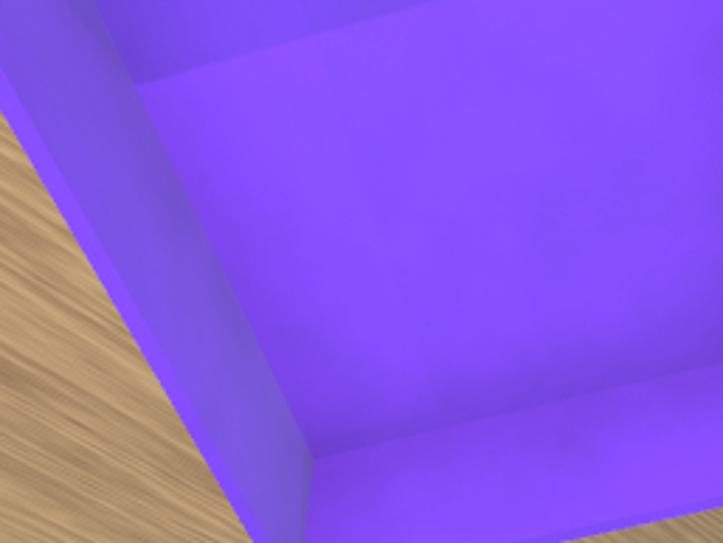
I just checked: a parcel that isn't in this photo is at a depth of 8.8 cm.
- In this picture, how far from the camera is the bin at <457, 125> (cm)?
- 22.6 cm
